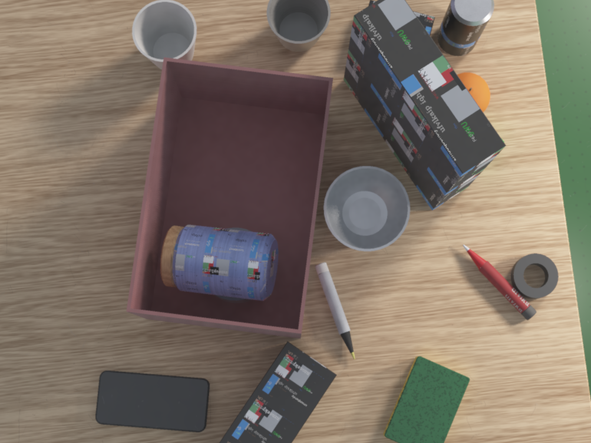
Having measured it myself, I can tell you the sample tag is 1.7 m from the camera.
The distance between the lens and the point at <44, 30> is 1.4 m.
